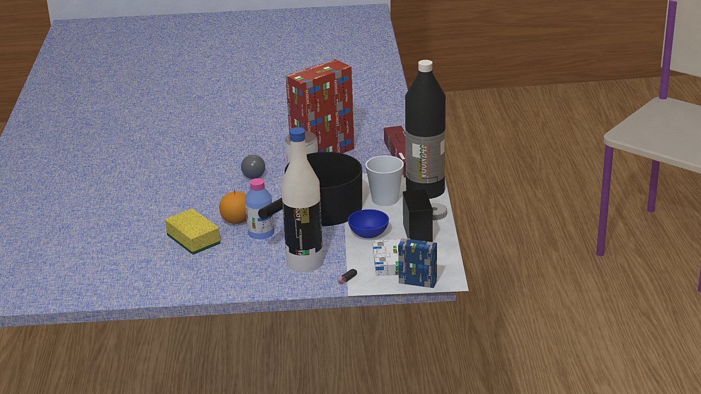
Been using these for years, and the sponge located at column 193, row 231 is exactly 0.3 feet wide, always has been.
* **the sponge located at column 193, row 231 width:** 0.3 feet
